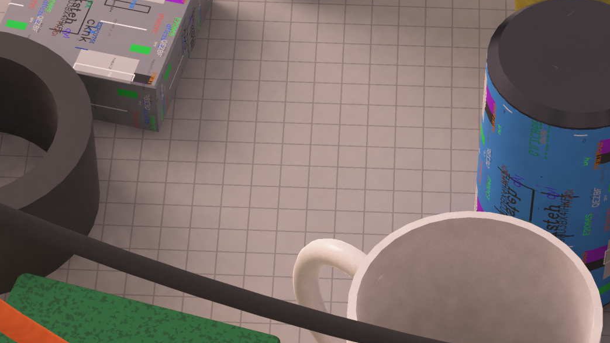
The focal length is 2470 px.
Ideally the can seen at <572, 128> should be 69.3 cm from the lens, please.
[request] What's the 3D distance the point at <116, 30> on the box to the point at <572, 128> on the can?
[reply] That's roughly 23.8 cm.
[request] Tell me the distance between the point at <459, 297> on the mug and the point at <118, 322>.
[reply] About 13.1 cm.
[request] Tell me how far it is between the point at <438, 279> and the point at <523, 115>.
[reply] Just about 6.9 cm.
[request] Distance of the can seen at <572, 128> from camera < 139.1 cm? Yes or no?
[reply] Yes.
